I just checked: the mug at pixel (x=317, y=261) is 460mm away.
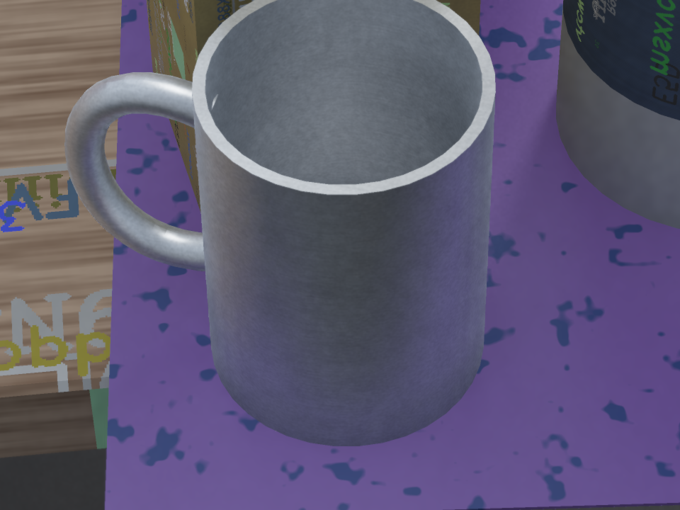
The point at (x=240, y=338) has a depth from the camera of 488mm.
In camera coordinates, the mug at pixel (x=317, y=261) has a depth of 460mm.
